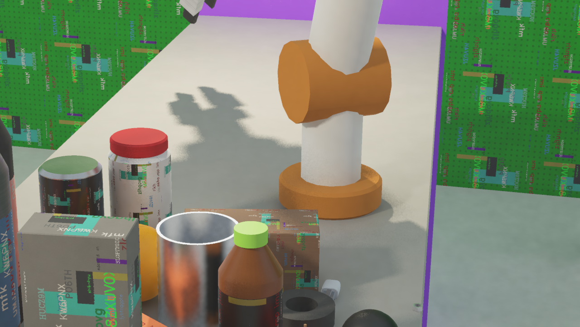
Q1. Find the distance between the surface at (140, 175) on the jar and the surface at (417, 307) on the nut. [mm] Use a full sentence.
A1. In the real scene, the surface at (140, 175) on the jar and the surface at (417, 307) on the nut are separated by 318 mm, point to point.

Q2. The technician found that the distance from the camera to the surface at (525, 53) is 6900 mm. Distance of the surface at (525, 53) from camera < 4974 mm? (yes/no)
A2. No.

